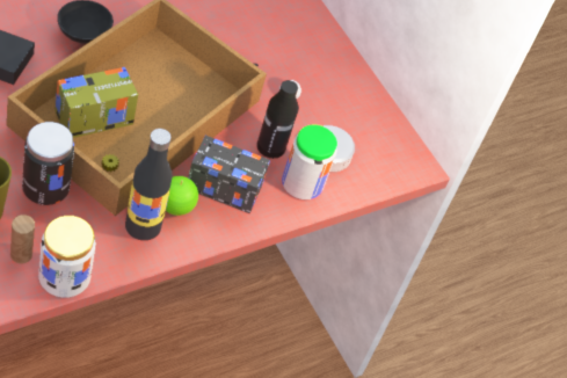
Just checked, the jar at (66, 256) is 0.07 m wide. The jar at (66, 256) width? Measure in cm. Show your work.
True span ≈ 7.0 cm (your figure)
So the width is 7.0 cm.
